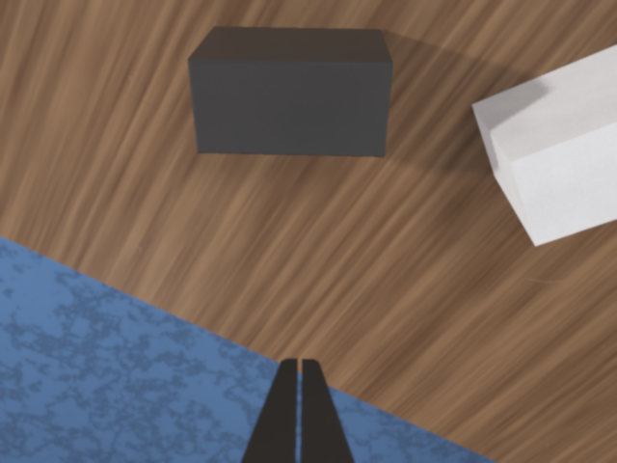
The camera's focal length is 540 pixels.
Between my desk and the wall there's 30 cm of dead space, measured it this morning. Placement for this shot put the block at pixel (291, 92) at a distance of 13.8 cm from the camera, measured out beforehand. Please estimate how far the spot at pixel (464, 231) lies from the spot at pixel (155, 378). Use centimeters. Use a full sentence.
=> Measured in 3D, the distance from the spot at pixel (464, 231) to the spot at pixel (155, 378) is 100.6 cm.
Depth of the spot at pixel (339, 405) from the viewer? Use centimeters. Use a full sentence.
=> In camera coordinates, the spot at pixel (339, 405) has a depth of 112.1 cm.
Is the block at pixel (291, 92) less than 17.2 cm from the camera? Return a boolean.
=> True
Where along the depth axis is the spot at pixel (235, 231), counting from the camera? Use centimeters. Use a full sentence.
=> The distance between the lens and the spot at pixel (235, 231) is 20.8 cm.
